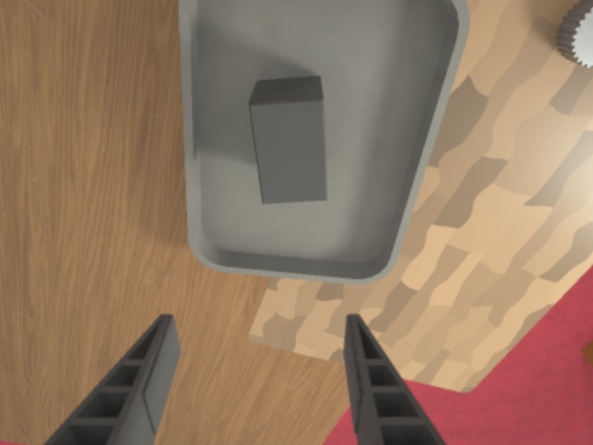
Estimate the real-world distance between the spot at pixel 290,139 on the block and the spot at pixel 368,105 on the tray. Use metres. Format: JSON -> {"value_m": 0.076}
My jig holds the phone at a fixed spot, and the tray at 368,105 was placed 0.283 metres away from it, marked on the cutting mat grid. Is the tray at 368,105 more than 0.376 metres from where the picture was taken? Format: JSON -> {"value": false}
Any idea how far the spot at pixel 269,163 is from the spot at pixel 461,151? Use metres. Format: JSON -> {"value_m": 0.153}
